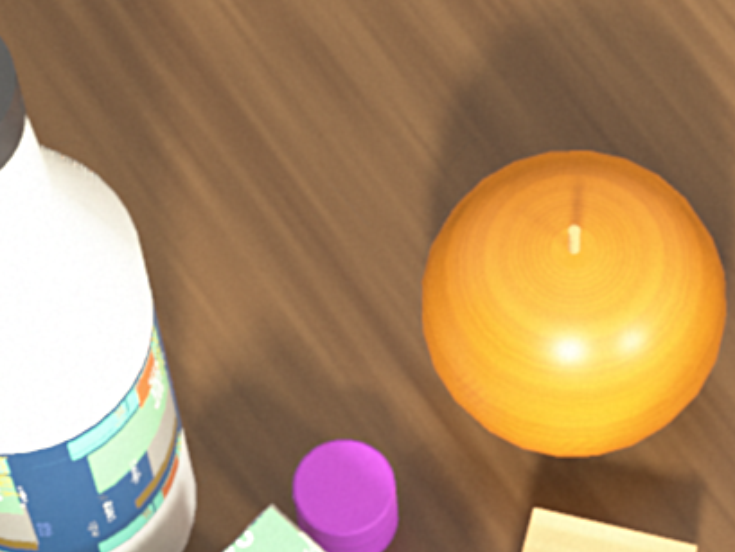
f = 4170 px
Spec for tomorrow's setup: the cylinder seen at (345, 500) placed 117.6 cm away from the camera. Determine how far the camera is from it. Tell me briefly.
Relative to the camera, the cylinder seen at (345, 500) sits at a depth of 95.8 cm.
